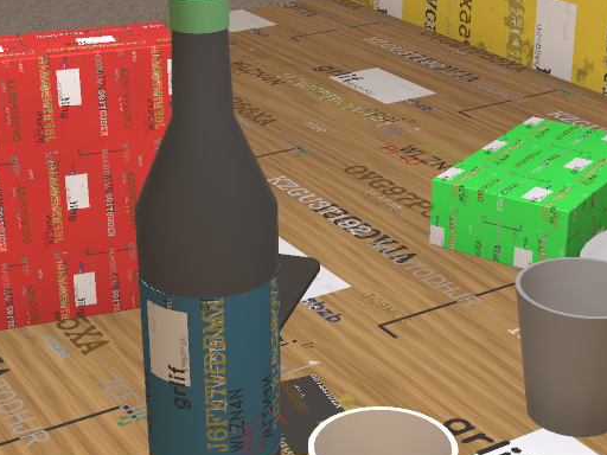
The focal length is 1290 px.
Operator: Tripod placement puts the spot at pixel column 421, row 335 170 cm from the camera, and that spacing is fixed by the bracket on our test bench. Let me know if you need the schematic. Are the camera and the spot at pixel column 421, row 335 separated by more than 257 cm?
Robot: nope
